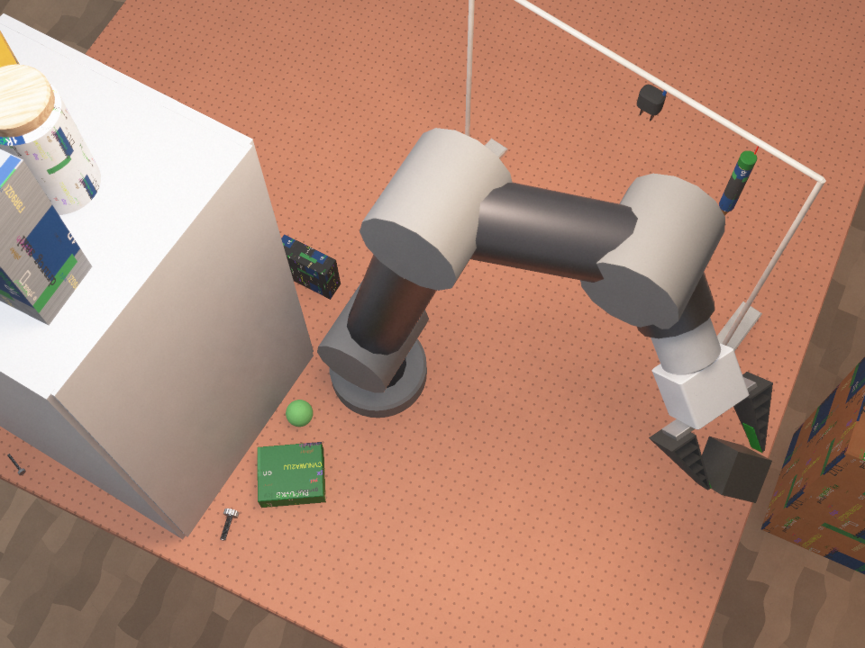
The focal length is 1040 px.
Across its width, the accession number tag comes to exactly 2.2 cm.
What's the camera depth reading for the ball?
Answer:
132.5 cm.
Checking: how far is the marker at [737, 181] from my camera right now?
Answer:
107.2 cm.
